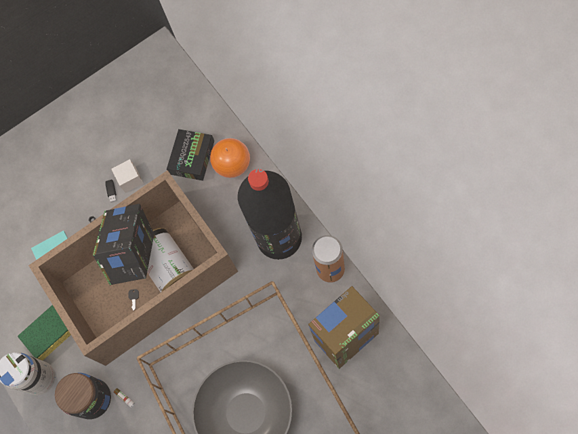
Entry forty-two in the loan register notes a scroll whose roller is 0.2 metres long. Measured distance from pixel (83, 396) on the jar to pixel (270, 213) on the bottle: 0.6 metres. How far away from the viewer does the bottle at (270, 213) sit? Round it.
1.7 metres
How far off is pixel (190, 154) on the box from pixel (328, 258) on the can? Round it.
0.5 metres
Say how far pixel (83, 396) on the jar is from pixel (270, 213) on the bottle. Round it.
0.6 metres
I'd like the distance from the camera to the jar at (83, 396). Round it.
1.8 metres
